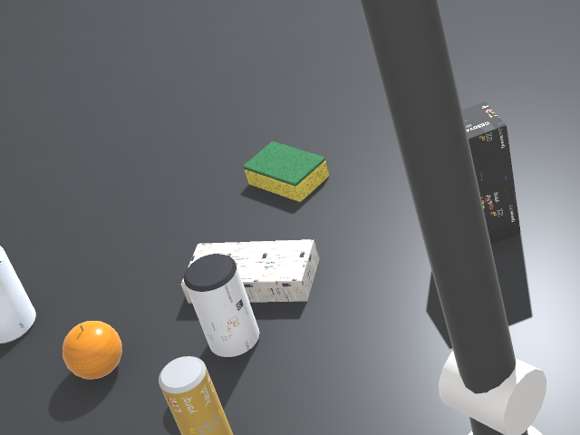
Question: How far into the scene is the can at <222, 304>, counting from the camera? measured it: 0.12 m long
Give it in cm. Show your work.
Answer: Actual size ≈ 12.0 cm (your figure)
Edges: (203, 256), (239, 354)
Size in pixels = √((239 − 203)² + (354 − 256)²) = 104 px
Focal length ≈ 1080 px
Depth = focal length × actual size ÷ size in pixels = 1080 × 12.0 ÷ 104 = 124.6 cm
